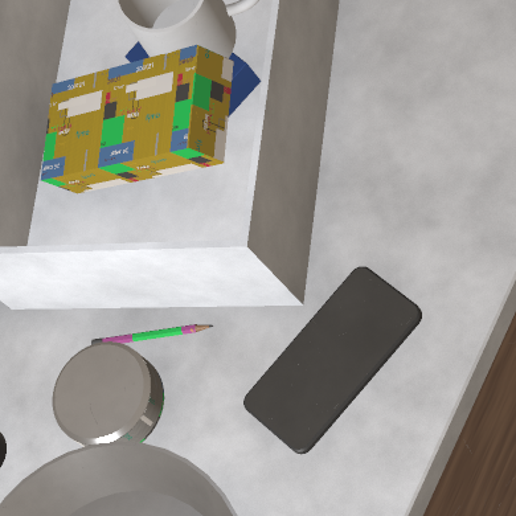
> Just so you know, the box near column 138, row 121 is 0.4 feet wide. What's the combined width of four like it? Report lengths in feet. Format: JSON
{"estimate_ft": 1.6}
